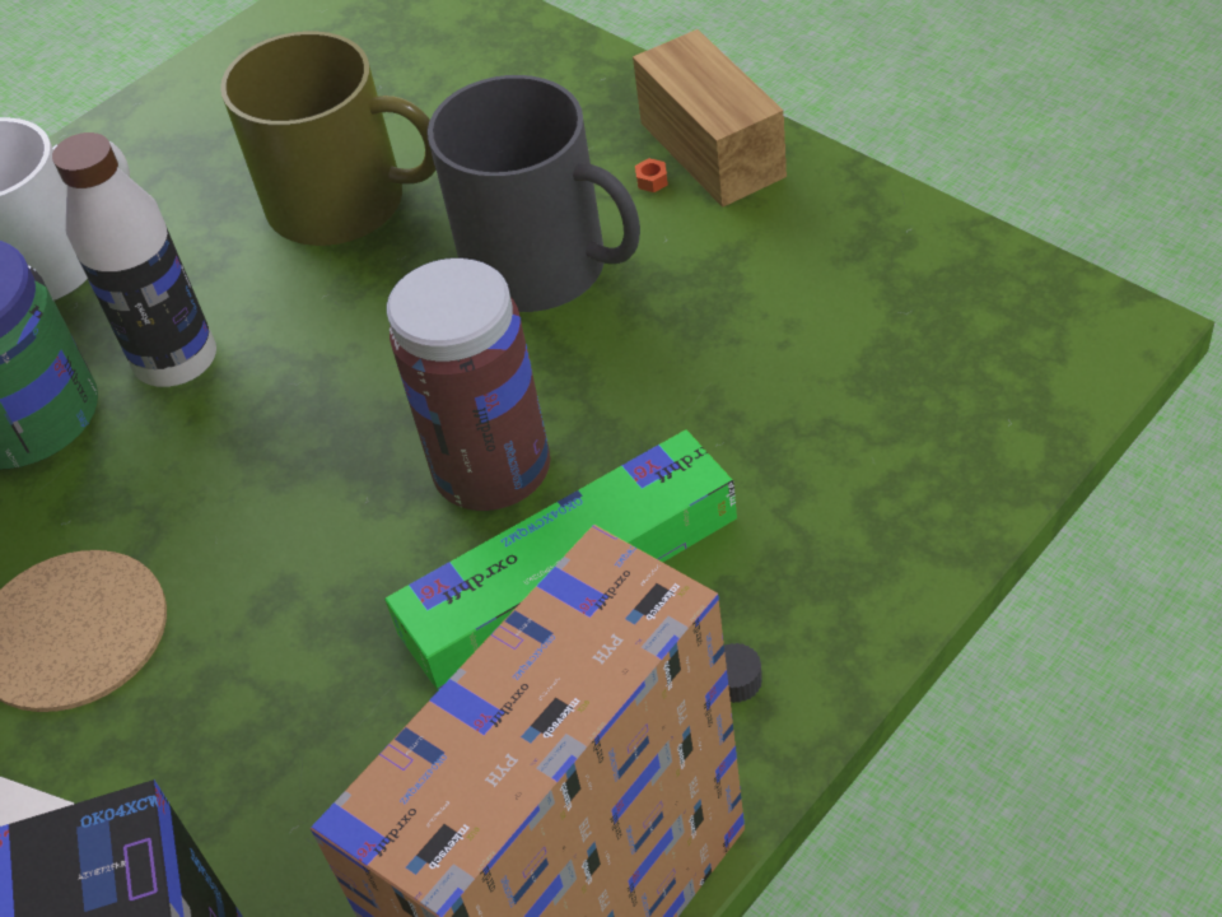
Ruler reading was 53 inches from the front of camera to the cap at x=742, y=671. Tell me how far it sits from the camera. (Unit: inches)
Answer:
53 inches
